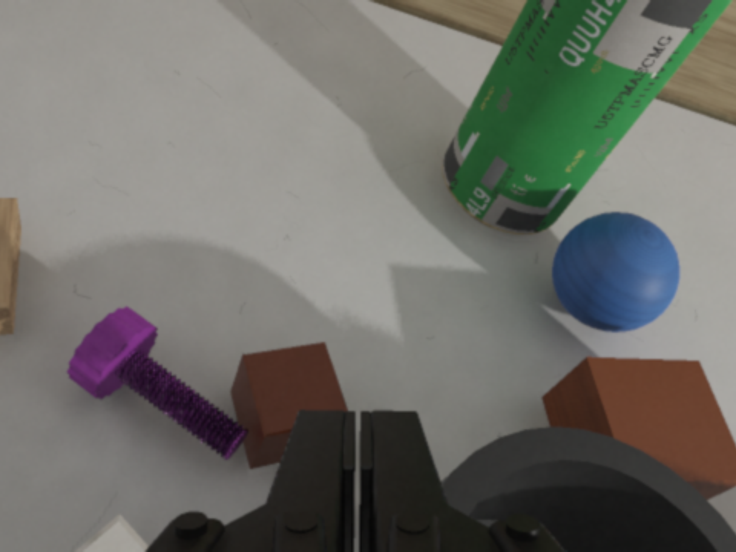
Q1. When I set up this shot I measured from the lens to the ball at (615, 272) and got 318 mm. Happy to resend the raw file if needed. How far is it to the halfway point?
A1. Going by the figure you gave, it's 159 mm.

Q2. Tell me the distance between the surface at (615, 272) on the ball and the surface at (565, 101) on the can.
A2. Straight line: 79 mm.

